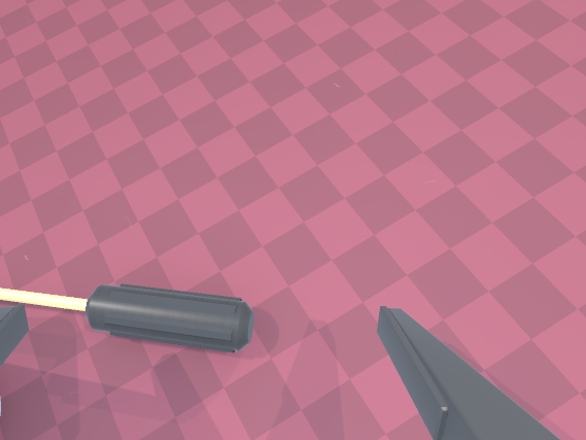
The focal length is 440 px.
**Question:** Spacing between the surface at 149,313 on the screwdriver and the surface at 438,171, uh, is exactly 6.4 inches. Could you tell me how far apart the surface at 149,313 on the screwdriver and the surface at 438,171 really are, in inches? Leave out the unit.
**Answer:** 6.4

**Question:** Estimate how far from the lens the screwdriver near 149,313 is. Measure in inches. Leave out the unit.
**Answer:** 7.4

